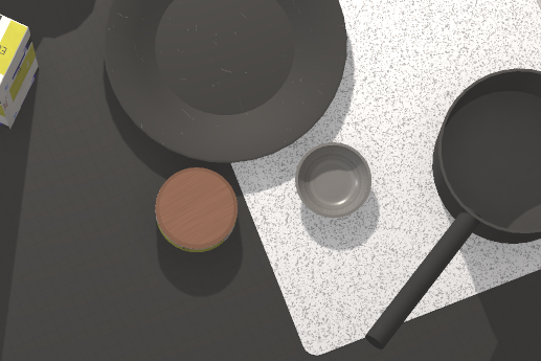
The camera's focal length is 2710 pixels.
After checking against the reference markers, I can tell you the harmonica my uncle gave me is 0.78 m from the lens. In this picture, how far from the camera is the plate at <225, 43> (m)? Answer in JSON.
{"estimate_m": 2.86}
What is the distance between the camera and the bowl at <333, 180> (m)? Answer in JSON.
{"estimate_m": 2.83}
